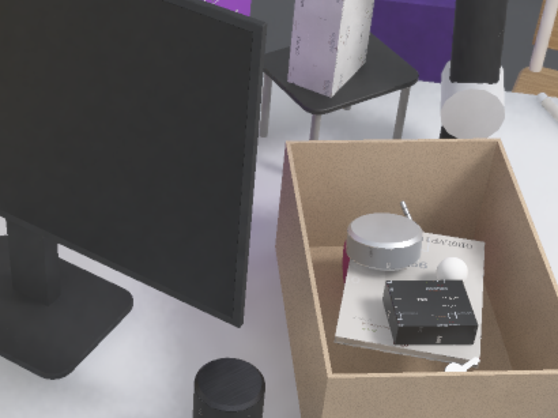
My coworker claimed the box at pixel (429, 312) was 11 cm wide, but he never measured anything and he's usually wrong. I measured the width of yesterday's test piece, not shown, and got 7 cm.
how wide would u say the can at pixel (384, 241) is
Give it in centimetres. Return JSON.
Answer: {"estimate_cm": 8}
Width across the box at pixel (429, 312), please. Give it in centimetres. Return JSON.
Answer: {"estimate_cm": 9}
